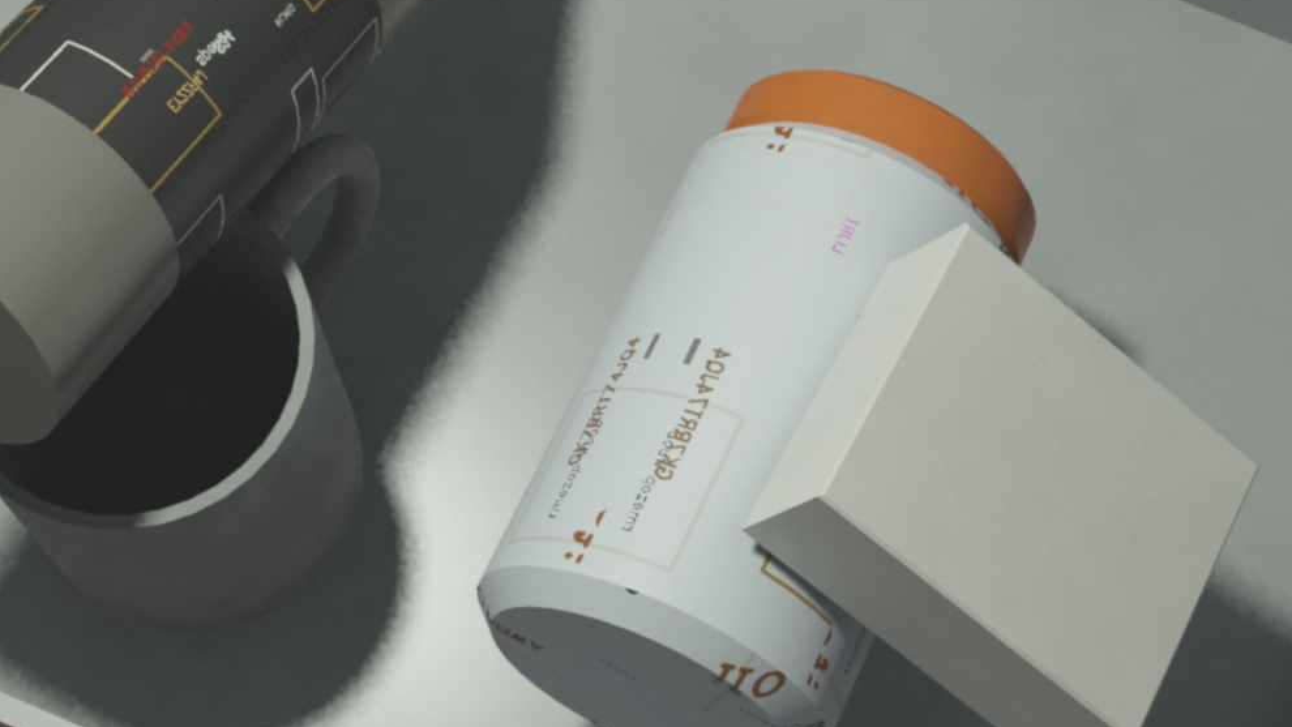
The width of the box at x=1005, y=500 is 9cm.
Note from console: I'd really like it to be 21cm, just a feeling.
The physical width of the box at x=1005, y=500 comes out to 9cm.
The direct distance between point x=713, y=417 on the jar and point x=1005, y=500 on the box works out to 6cm.
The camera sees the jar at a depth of 63cm.
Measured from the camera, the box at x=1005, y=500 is 61cm away.
